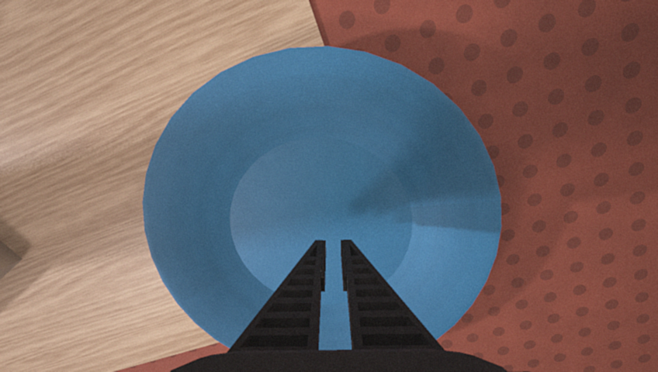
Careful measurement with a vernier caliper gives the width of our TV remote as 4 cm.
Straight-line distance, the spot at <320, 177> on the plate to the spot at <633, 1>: 20.2 cm.
